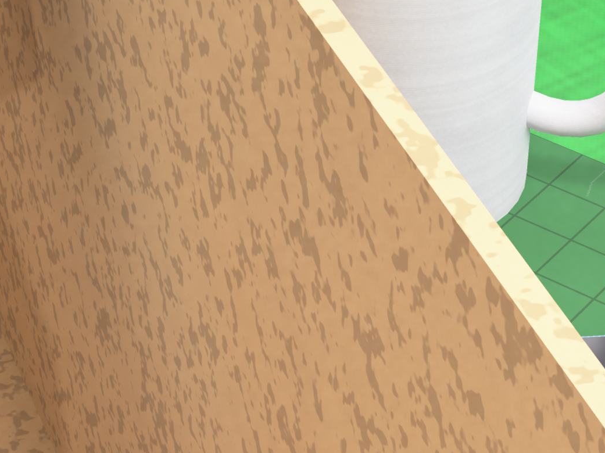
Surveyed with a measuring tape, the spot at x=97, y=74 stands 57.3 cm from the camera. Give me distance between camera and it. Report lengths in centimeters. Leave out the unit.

57.3

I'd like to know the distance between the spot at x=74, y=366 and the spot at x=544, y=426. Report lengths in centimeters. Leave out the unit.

33.2

